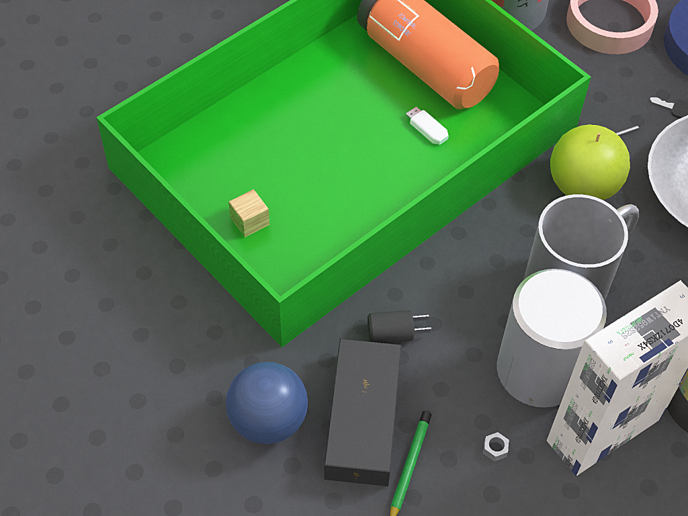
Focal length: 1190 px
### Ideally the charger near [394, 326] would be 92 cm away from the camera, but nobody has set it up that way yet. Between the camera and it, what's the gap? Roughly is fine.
Around 102 cm.

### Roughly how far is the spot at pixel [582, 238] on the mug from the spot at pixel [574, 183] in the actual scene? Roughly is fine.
Around 6 cm.

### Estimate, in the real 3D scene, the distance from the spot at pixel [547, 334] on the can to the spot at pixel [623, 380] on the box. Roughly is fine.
Around 9 cm.

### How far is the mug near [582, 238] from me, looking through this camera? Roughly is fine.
Around 106 cm.

